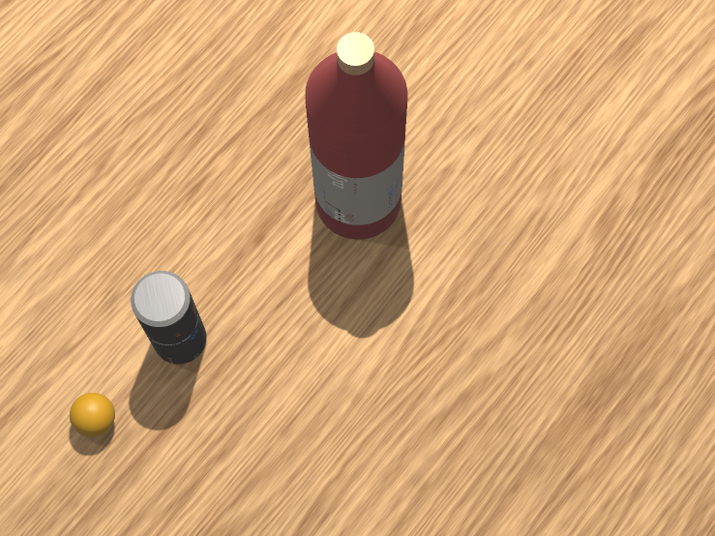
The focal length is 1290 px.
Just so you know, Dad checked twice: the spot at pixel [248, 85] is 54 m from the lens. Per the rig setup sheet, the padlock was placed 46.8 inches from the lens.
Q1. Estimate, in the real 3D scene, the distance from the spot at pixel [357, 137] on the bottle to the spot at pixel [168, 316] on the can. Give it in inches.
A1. 9.2 inches

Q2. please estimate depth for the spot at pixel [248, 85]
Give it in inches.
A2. 54 m can't be right. It looks like about 54.1 inches.

